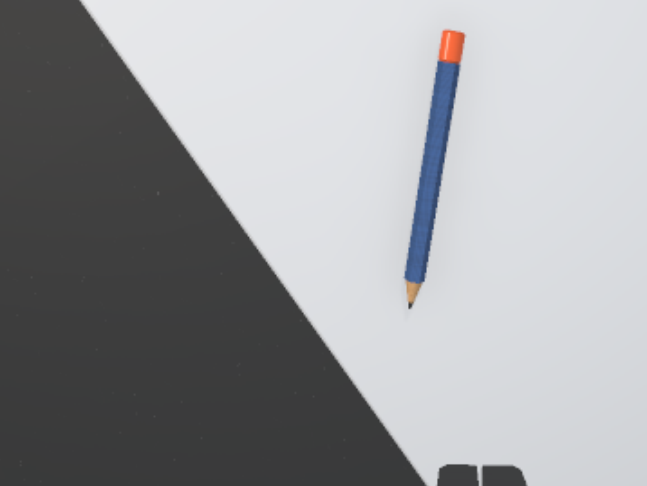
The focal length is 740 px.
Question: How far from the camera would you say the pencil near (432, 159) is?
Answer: 336 mm

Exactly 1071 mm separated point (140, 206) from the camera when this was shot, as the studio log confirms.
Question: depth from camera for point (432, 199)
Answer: 333 mm

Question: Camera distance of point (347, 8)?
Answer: 325 mm

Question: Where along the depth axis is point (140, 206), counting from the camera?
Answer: 1071 mm

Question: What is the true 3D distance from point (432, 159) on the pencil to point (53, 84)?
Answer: 830 mm

